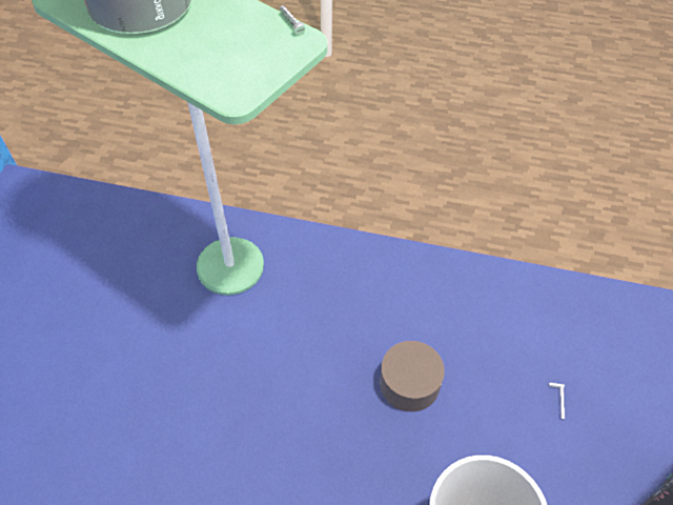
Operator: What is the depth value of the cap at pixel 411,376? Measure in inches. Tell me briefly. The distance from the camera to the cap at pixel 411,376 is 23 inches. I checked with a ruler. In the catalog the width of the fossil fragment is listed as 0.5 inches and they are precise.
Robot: The camera sees the cap at pixel 411,376 at a depth of 23 inches.
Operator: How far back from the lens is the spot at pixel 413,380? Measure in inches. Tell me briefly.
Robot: Along the camera's viewing axis, the spot at pixel 413,380 is 22.9 inches out.
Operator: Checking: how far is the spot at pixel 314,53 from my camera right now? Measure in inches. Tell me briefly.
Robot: The distance between the lens and the spot at pixel 314,53 is 16.8 inches.
